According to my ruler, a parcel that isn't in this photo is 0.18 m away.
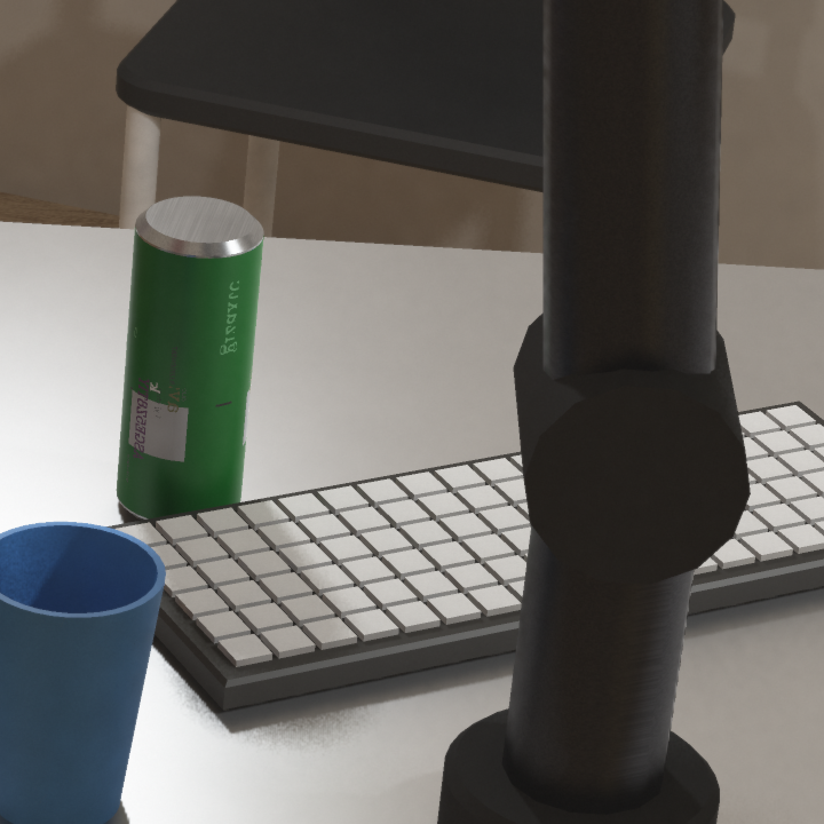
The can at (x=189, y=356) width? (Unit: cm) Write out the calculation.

Depth: about 170.5 cm
Edges: (126, 355), (252, 364)
Size in the image = sqrt((252 - 126)^2 + (364 - 355)^2) = 126 px
Focal length: about 4120 px
Actual size = depth * size in the image / focal length = 170.5 * 126 / 4120 = 5.2 cm
